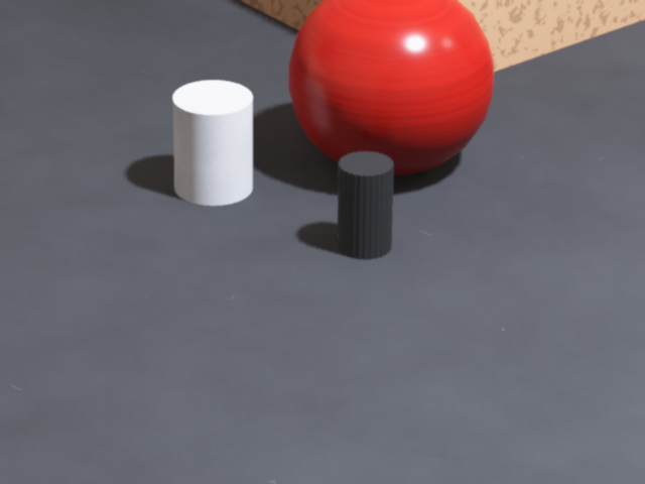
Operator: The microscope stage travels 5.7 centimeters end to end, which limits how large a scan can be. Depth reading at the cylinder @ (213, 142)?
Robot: 89.7 centimeters
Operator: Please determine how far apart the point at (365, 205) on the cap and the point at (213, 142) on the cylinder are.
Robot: 6.2 centimeters
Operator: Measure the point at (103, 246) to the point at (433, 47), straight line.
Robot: 12.6 centimeters
